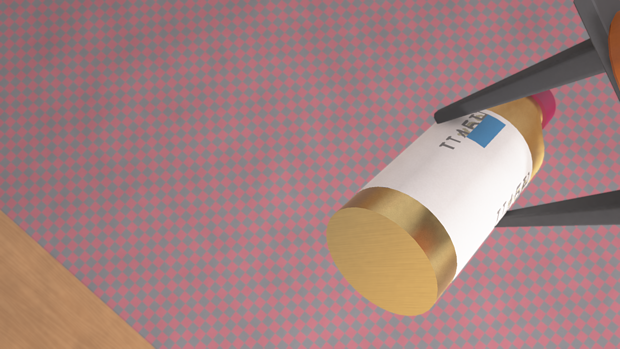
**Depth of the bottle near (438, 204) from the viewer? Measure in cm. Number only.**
20.8

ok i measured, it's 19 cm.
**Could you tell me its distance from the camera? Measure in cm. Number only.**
19

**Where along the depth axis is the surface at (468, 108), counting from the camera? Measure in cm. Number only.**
21.6

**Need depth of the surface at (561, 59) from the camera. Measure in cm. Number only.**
18.1

